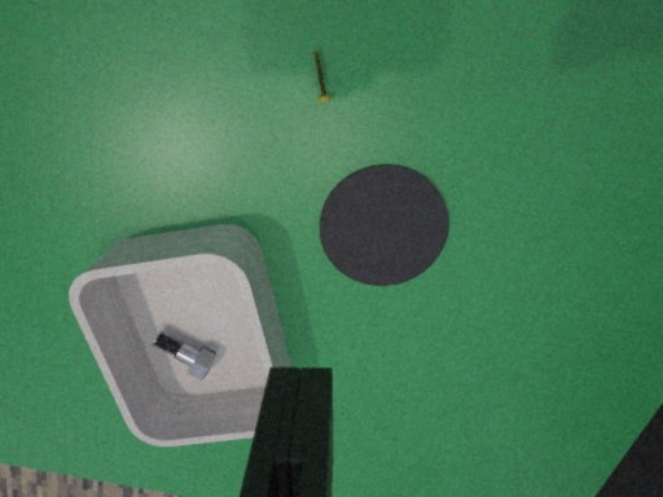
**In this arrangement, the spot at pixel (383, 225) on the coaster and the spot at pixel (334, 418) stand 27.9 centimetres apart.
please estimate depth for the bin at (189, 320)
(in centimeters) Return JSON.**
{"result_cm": 52.6}

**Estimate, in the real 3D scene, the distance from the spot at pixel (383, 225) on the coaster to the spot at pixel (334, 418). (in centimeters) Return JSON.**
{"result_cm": 27.9}

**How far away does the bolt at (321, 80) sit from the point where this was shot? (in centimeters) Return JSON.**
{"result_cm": 41}

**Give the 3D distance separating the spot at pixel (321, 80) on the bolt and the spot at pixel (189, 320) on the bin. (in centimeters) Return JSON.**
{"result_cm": 30.7}

